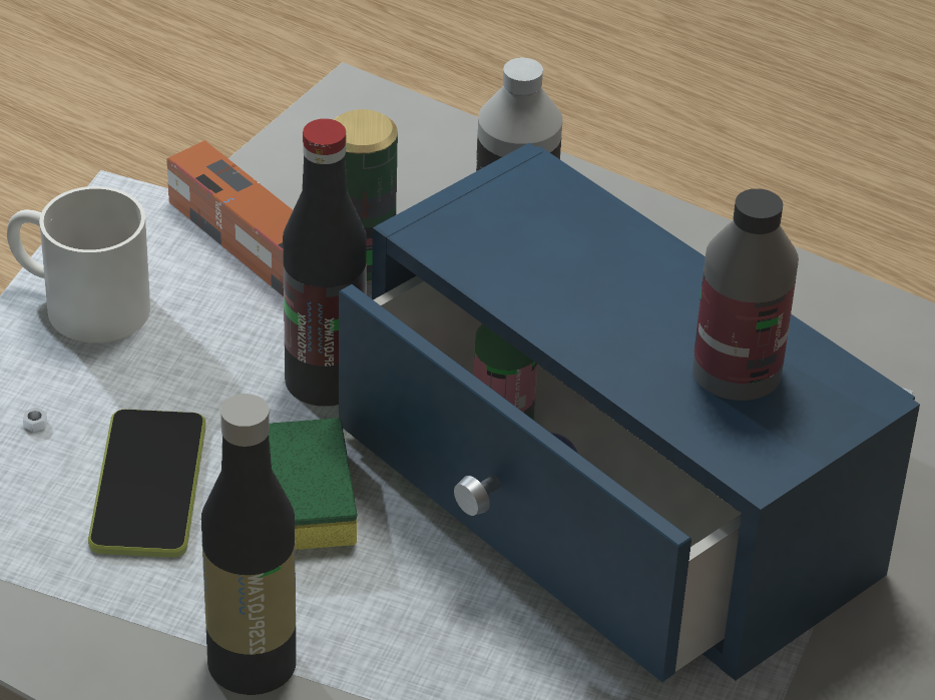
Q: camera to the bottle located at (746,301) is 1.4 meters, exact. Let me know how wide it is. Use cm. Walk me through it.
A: Depth = 140.0 cm (from the question)
Edges: (702, 288), (792, 300)
Size in pixels = √((792 - 702)² + (300 - 288)²) = 91 px
Focal length ≈ 2810 px
True size = depth × size in pixels / focal length = 140.0 × 91 / 2810 = 4.5 cm
